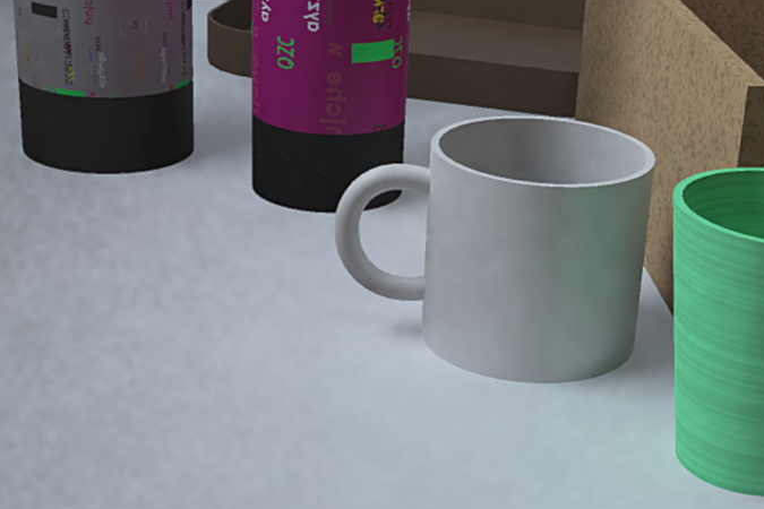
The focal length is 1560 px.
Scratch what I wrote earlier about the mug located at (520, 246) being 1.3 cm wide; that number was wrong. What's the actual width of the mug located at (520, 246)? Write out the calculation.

Depth ~ 61.4 cm
Opposite edges: (333, 226), (643, 262)
Size in the image = sqrt((643 - 333)**2 + (262 - 226)**2) = 312 px
Physical size = depth * size in the image / focal length = 61.4 * 312 / 1560 = 12.3 cm
